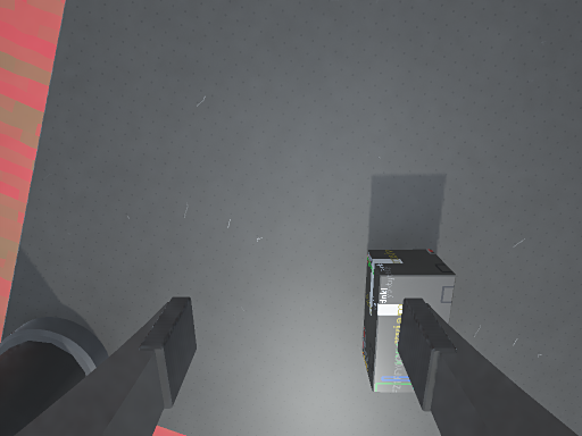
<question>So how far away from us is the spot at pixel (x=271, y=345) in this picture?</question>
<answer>28 centimetres.</answer>
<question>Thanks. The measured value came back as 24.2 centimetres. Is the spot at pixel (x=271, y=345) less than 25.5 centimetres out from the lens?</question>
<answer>Yes.</answer>
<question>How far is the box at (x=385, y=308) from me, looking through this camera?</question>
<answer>18.7 centimetres.</answer>
